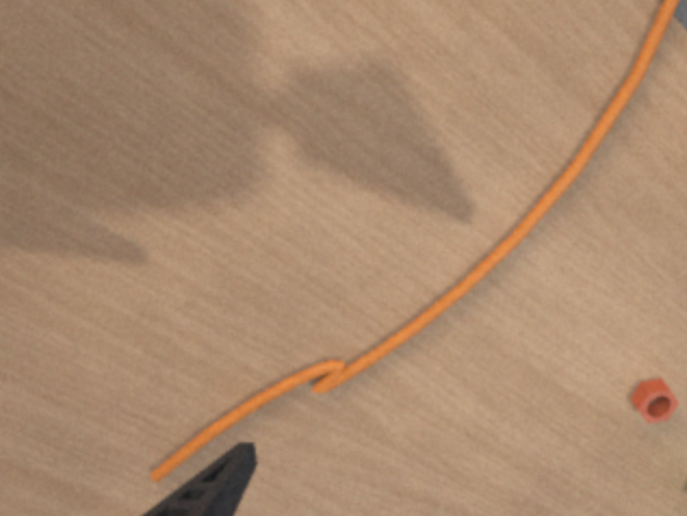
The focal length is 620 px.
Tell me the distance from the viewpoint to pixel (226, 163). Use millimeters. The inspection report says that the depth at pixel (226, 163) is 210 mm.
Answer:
210 mm
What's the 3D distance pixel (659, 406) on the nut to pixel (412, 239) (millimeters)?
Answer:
around 134 mm
